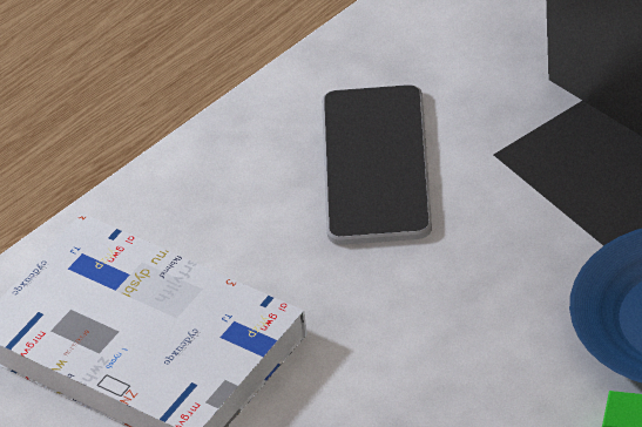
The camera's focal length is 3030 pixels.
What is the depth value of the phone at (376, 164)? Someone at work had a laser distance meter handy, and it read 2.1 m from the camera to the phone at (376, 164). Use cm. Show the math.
Distance ≈ 210.0 cm (your figure)
Answer: 210.0 cm
